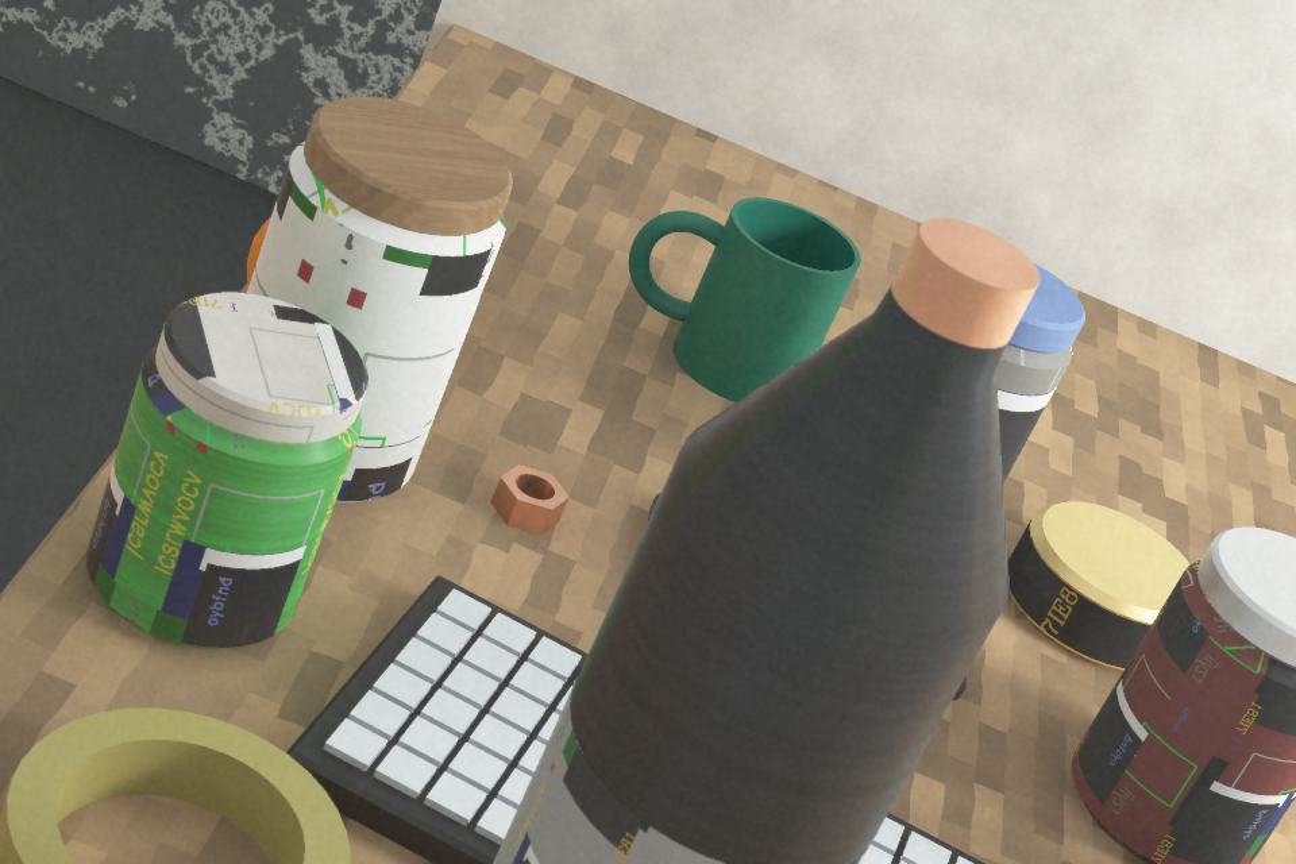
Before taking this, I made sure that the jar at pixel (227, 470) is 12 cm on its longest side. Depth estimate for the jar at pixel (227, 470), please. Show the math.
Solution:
True size ≈ 12.0 cm (your figure)
Opposite edges: (177, 642), (280, 302)
Size in the image = √((280 - 177)² + (642 - 302)²) = 355 px
Focal length ≈ 2320 px
Distance from the camera = focal length × true size / size in the image = 2320 × 12.0 / 355 = 78.4 cm
